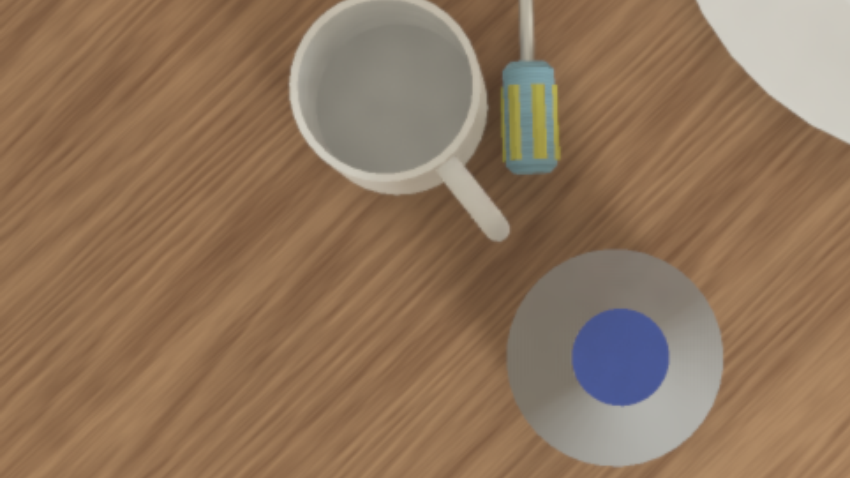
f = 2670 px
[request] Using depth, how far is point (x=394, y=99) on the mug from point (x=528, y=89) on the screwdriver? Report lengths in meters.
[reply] Roughly 0.06 m
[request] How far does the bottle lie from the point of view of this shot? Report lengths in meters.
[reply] Roughly 0.821 m
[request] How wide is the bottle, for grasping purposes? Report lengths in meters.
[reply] Roughly 0.075 m
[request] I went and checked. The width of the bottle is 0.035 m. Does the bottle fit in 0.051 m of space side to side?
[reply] Yes
